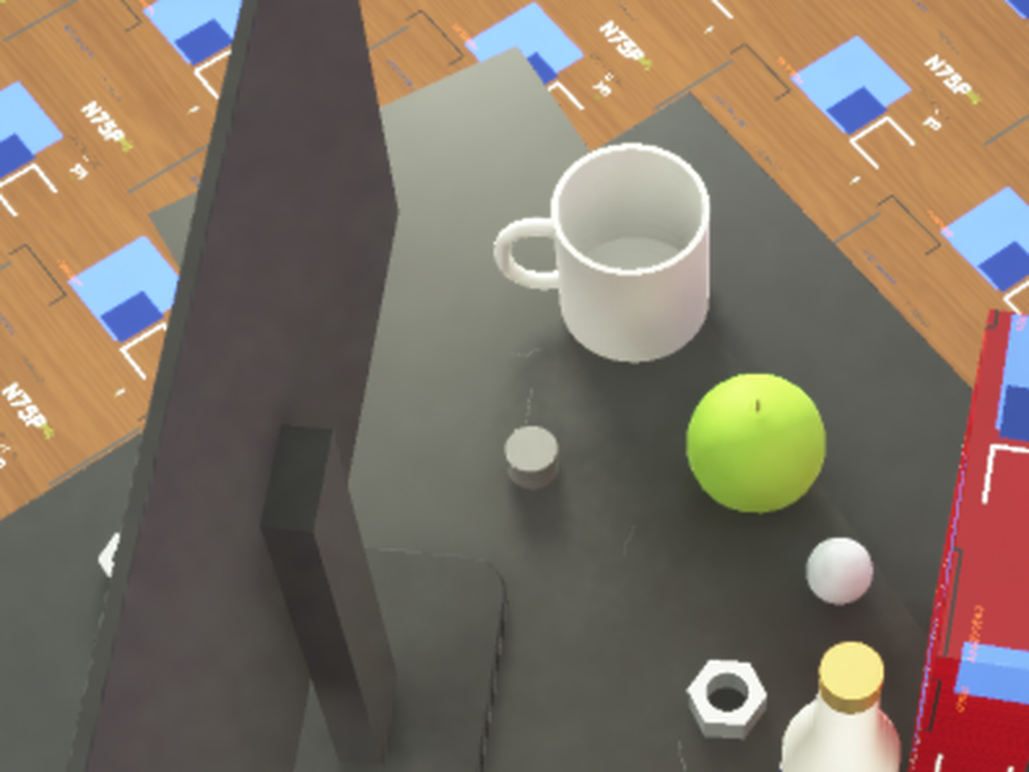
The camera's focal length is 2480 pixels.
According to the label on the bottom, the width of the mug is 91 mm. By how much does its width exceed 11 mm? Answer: 80 mm.
